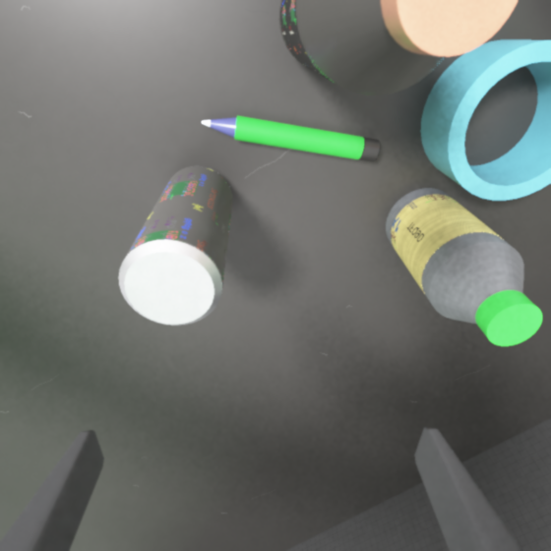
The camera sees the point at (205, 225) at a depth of 21.5 centimetres.
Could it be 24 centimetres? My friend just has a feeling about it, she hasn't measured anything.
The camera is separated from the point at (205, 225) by 21.5 centimetres.
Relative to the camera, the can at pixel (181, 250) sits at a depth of 18.7 centimetres.
